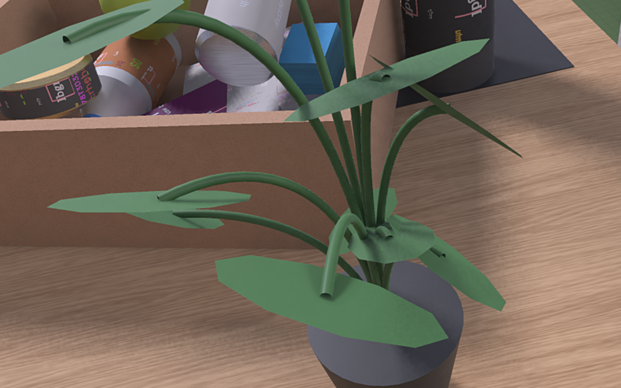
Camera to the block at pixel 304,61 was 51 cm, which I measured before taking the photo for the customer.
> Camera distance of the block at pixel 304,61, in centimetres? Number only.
51
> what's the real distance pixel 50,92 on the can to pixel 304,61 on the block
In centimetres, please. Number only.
19.7
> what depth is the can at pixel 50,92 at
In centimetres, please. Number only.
51.9
